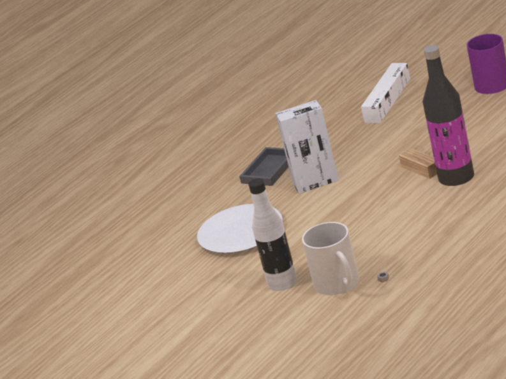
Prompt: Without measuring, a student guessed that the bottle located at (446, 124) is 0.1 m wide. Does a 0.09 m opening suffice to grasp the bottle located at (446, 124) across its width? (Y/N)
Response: Y

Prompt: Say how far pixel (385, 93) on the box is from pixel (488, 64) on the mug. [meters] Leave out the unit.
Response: 0.24

